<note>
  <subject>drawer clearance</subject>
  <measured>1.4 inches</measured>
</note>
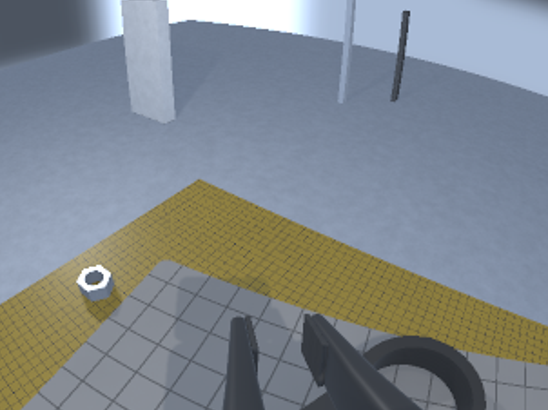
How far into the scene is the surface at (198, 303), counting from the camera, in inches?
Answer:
11.2 inches
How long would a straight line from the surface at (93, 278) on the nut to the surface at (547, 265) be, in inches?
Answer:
69.3 inches
